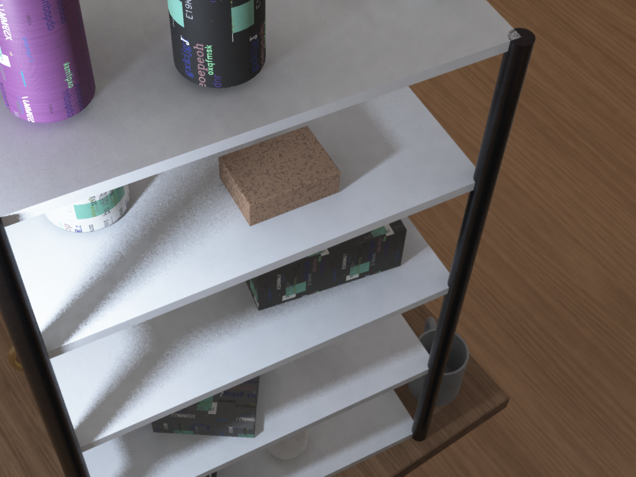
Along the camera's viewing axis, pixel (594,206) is 261.8 centimeters out.
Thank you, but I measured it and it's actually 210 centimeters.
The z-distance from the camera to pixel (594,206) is 210 centimeters.
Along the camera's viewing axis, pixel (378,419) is 102.4 centimeters out.
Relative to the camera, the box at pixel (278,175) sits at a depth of 67.1 centimeters.
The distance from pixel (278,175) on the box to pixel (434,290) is 20.2 centimeters.
